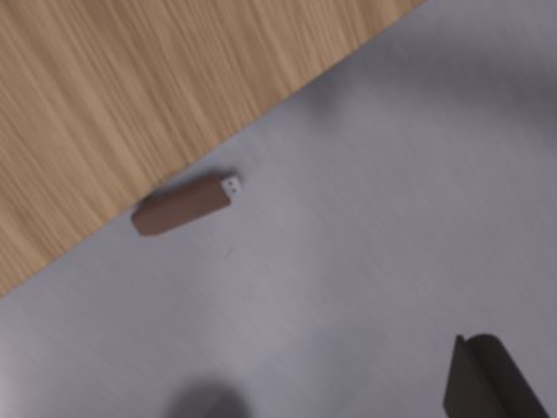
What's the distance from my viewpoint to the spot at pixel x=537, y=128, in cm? 21
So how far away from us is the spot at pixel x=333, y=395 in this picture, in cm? 27.1
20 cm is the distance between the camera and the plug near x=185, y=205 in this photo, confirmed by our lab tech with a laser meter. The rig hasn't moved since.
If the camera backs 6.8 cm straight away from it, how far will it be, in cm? 26.8
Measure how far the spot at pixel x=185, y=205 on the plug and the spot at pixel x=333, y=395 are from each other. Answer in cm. 13.5
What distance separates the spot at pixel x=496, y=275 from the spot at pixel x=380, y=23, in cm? 13
